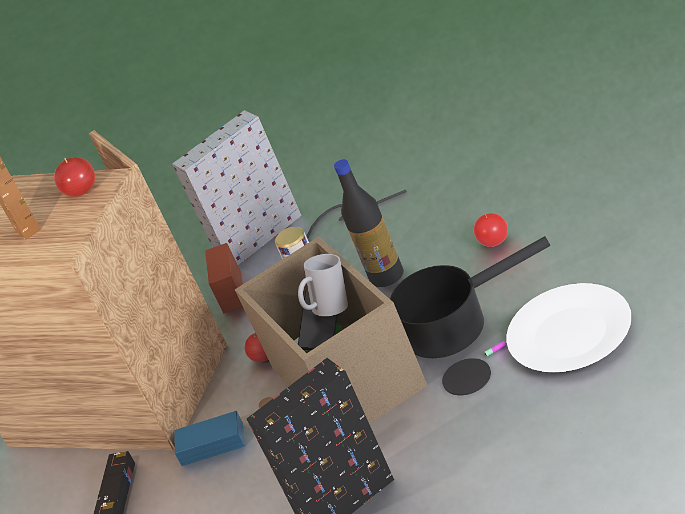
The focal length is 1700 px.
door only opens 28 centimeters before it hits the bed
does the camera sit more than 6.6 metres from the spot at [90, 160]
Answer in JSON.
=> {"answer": false}
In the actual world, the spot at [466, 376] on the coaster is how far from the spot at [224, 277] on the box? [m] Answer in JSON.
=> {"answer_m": 0.63}
